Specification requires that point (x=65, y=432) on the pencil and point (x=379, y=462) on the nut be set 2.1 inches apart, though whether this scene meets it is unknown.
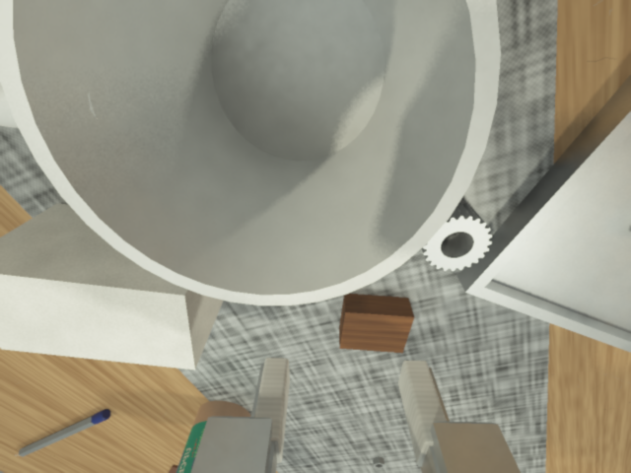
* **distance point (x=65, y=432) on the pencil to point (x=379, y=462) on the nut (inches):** 10.7
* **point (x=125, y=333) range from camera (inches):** 4.9
